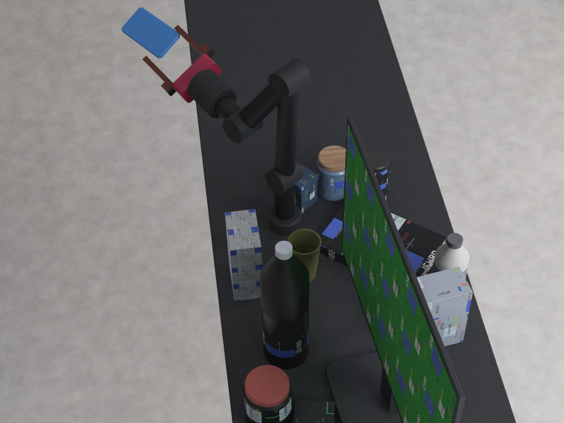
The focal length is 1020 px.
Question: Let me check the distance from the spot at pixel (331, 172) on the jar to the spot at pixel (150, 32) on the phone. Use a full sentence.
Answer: A string stretched from the spot at pixel (331, 172) on the jar to the spot at pixel (150, 32) on the phone would measure 0.48 m.

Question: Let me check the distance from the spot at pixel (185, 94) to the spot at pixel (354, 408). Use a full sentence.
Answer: The spot at pixel (185, 94) and the spot at pixel (354, 408) are 0.7 m apart.

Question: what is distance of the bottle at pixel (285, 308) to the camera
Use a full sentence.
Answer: The distance between the lens and the bottle at pixel (285, 308) is 1.8 m.

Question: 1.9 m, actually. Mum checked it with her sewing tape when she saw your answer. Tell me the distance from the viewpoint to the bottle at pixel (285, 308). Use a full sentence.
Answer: The bottle at pixel (285, 308) has a depth from the camera of 1.9 m.

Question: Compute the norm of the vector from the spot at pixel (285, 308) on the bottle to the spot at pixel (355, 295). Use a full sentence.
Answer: The spot at pixel (285, 308) on the bottle and the spot at pixel (355, 295) are 0.31 m apart.

